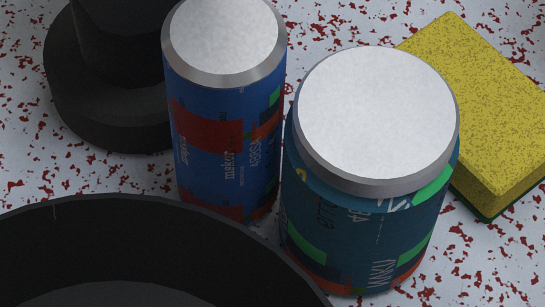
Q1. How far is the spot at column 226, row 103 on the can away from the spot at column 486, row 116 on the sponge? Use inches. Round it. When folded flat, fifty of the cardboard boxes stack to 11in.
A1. ~6in

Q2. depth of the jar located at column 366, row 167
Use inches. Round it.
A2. ~17in

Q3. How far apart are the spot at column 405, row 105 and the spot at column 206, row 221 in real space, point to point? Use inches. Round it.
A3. ~4in

